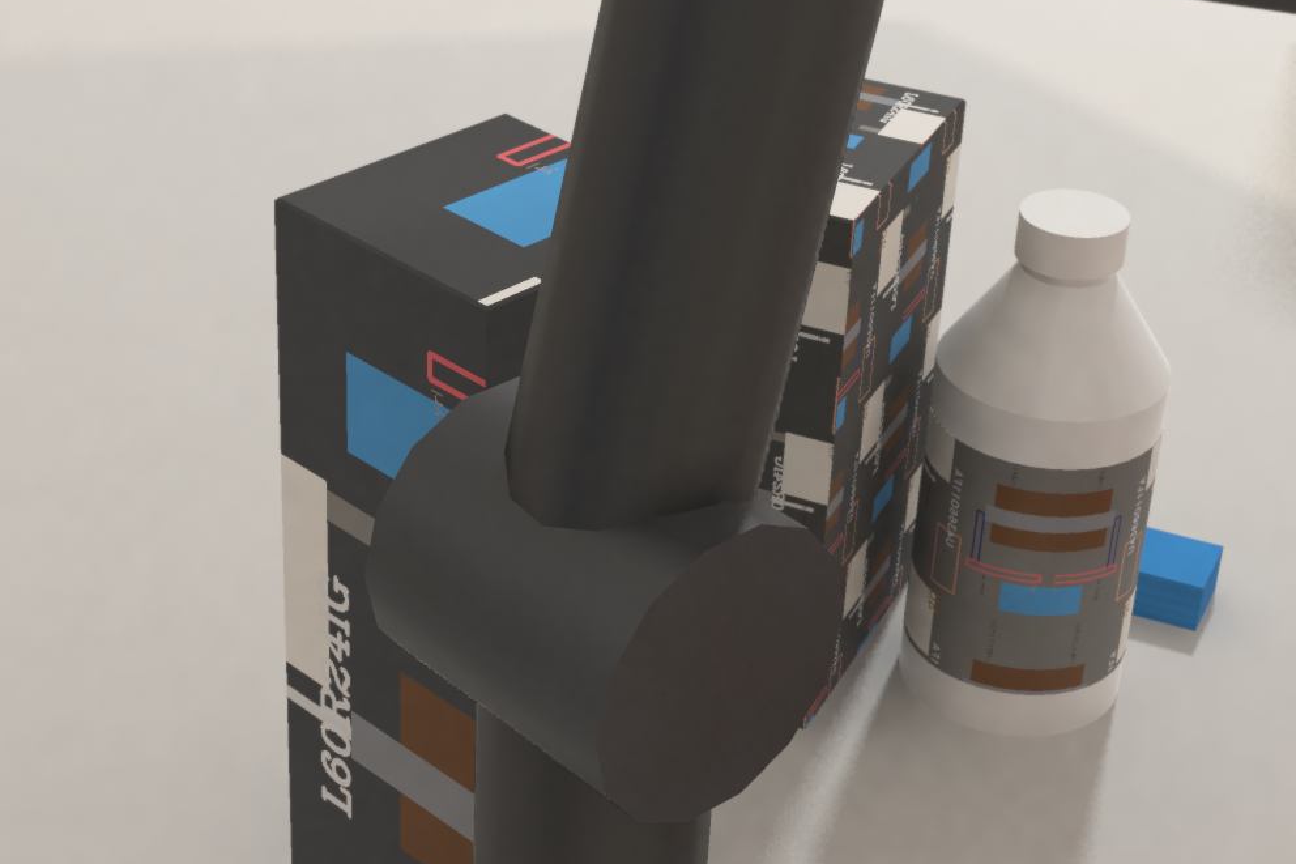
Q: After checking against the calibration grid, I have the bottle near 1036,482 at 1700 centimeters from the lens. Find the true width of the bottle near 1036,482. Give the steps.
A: 1700 centimeters can't be right, so I'll go by the picture.
Distance from the camera ≈ 78.2 cm
Opposite edges: (925, 443), (1154, 480)
Size in the image = √((1154 − 925)² + (480 − 443)²) = 232 px
Focal length ≈ 2760 px
Physical size = distance from the camera × size in the image ÷ focal length = 78.2 × 232 ÷ 2760 = 6.6 cm
